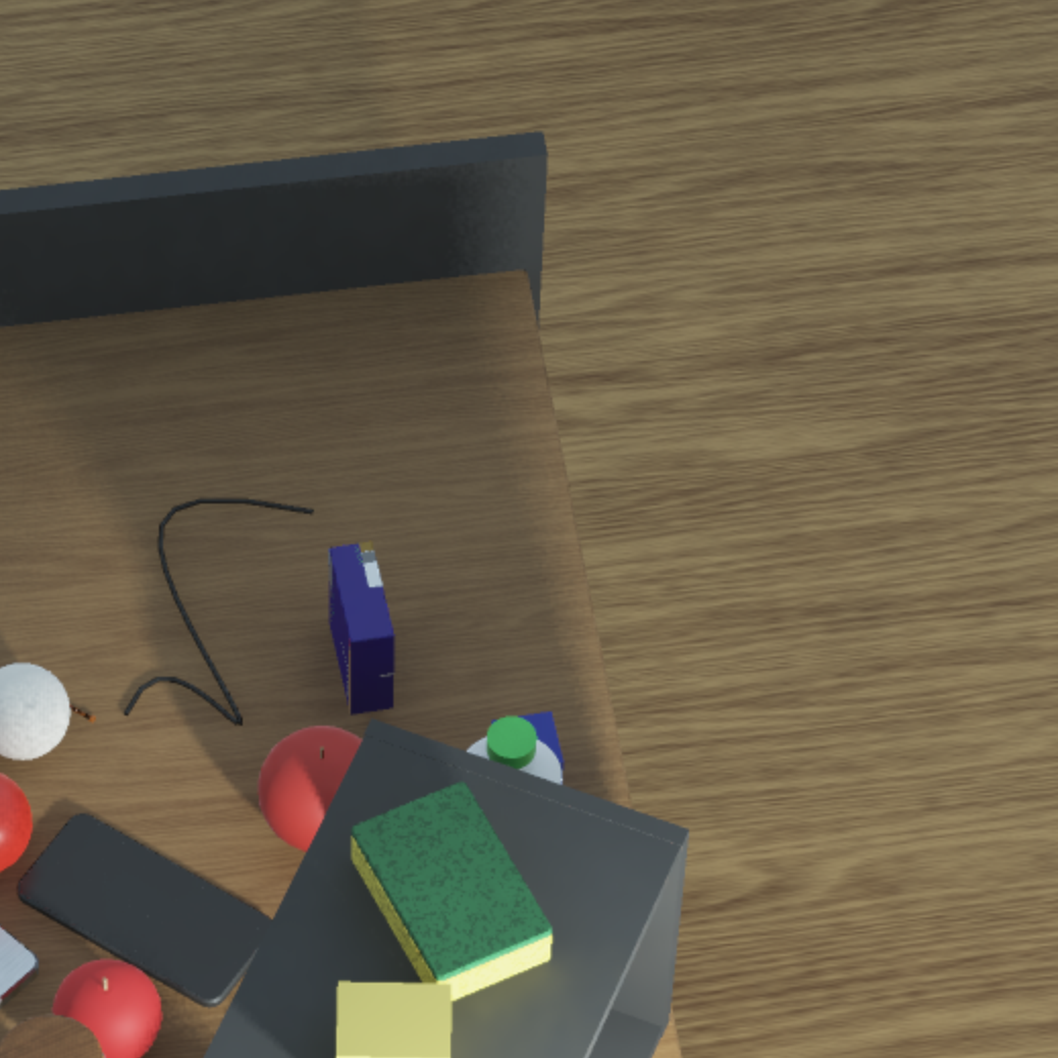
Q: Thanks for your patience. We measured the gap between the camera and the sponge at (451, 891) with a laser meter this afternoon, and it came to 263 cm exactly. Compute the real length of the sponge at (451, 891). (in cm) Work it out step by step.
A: Distance from the camera ≈ 263.0 cm (as stated)
Endpoints: (402, 807), (501, 979)
Span in pixels = √((501 - 402)² + (979 - 807)²) = 198 px
Focal length ≈ 5380 px
True span = distance from the camera × span in pixels / focal length = 263.0 × 198 / 5380 = 9.7 cm
